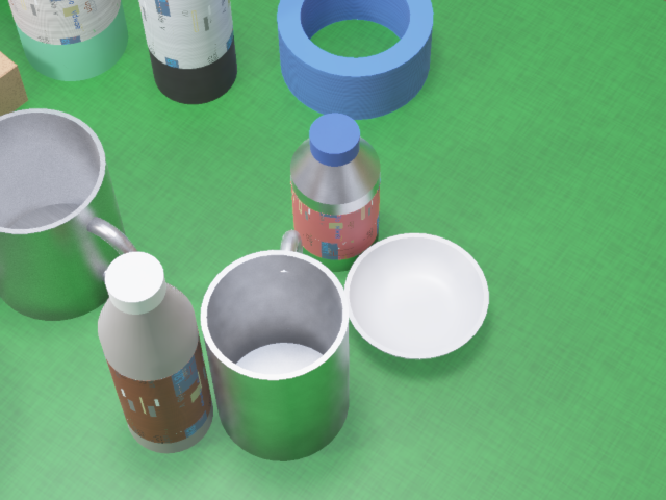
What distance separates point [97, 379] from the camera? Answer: I'd say 34.5 in.
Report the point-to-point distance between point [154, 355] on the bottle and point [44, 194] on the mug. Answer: It comes to 8.8 in.
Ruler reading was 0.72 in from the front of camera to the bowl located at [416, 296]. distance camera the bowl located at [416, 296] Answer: About 35.5 in, going by the photo. Is 0.72 in a typo?
